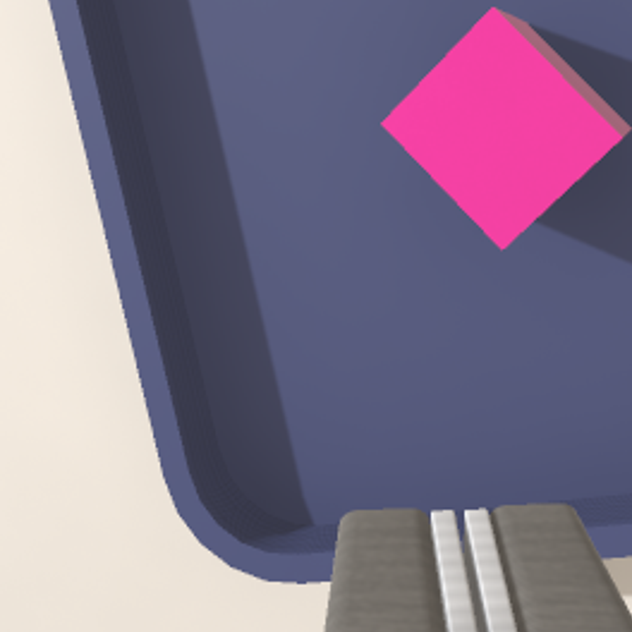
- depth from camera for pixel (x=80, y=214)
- roughly 27.6 centimeters
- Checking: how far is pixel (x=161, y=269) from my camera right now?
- roughly 25.9 centimeters
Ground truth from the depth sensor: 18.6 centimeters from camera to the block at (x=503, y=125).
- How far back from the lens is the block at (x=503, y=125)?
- 18.6 centimeters
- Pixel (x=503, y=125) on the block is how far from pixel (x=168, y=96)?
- roughly 10.4 centimeters
